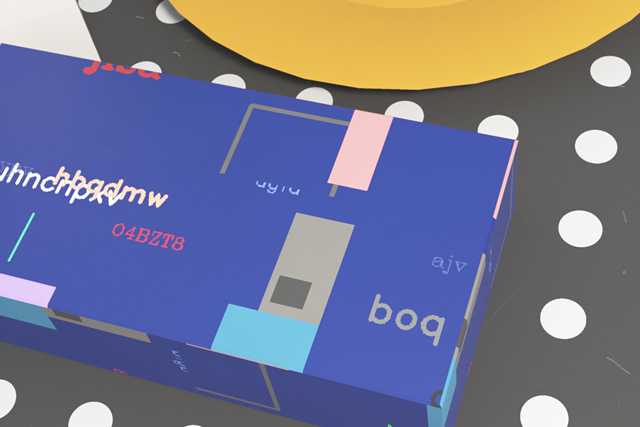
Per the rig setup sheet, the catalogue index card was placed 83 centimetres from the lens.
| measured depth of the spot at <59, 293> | 32 centimetres. |
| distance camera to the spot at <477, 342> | 34 centimetres. |
